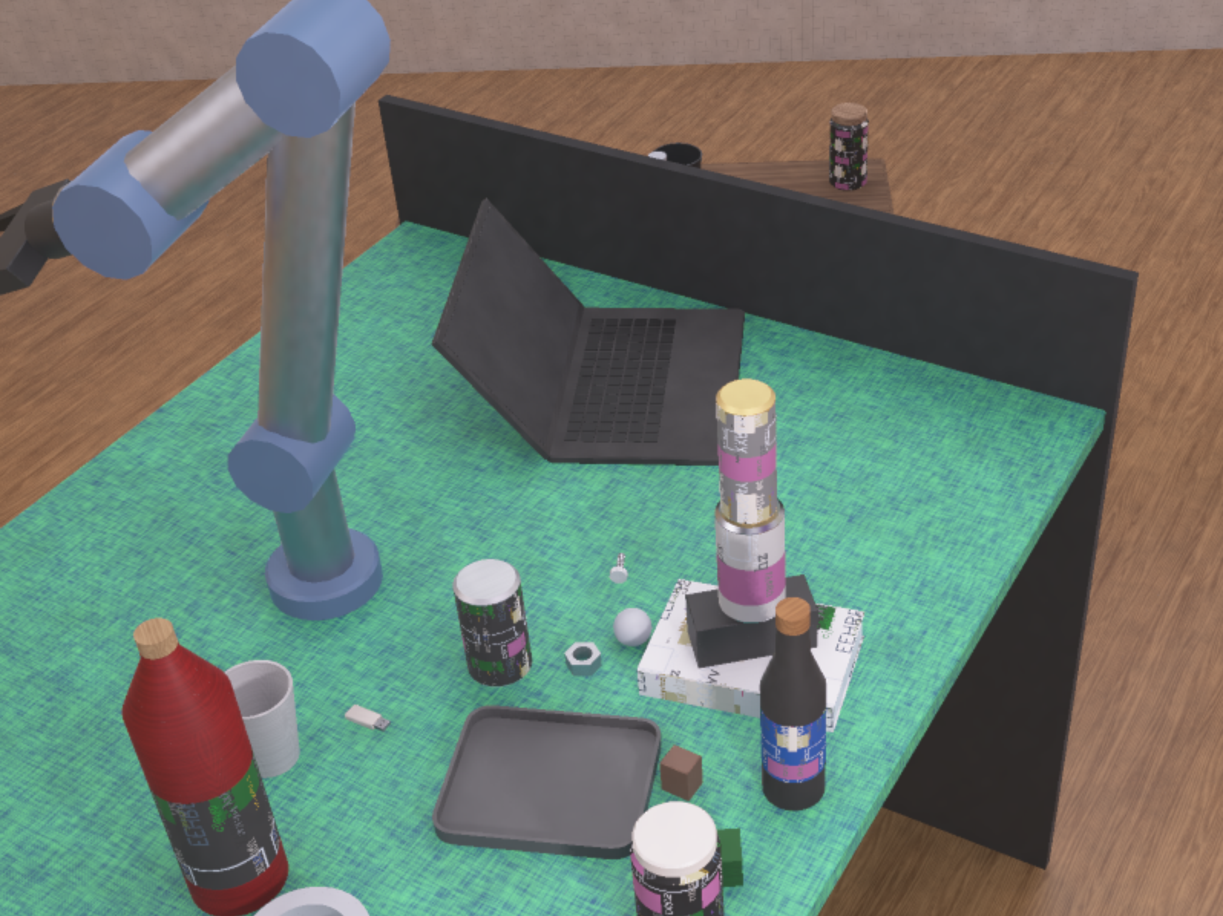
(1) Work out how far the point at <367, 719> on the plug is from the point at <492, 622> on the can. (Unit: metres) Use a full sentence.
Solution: The straight-line distance between the point at <367, 719> on the plug and the point at <492, 622> on the can is 0.16 meters.
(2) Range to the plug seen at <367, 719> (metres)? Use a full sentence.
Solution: The z-distance from the camera to the plug seen at <367, 719> is 1.63 meters.
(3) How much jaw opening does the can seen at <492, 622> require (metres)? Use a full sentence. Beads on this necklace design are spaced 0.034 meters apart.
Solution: Width-wise, the can seen at <492, 622> comes in at 0.06 meters.
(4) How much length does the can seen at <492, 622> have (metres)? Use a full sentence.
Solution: The span of the can seen at <492, 622> along its longest direction is 0.13 meters.
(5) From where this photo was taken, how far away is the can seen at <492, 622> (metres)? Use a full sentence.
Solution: In camera coordinates, the can seen at <492, 622> has a depth of 1.6 meters.
